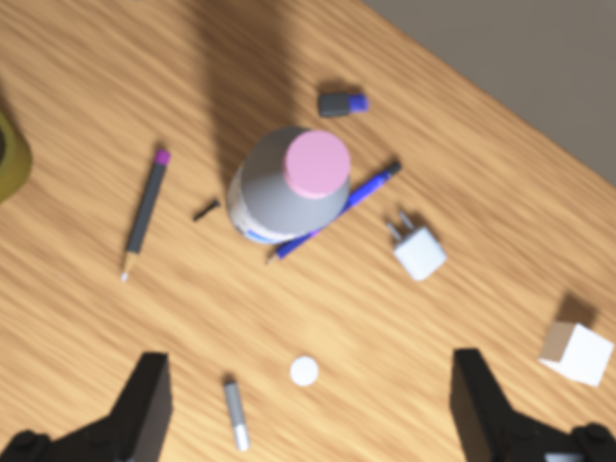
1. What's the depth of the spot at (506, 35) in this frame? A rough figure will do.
Somewhere near 137 centimetres.
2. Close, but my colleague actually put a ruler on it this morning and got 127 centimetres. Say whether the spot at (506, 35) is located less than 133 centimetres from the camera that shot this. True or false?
True
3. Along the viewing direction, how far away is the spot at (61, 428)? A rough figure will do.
It's 41 centimetres away.
